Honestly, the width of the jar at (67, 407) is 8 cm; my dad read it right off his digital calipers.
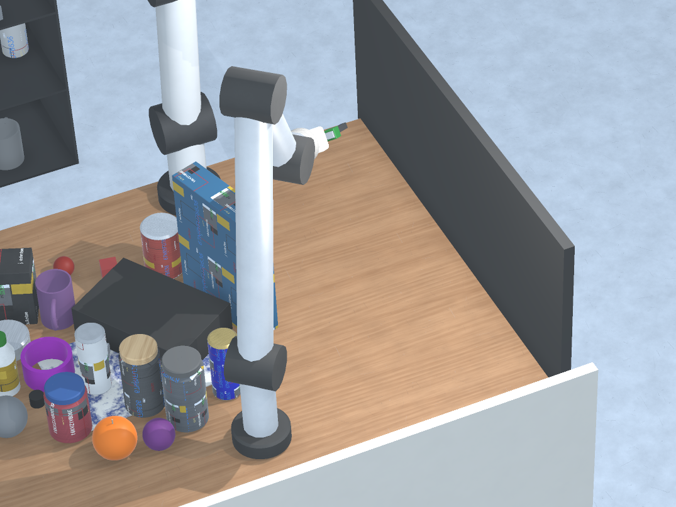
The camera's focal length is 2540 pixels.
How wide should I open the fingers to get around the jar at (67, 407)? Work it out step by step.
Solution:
Real span = 8.0 cm (your figure)
No estimate is needed, so the answer is 8.0 cm.
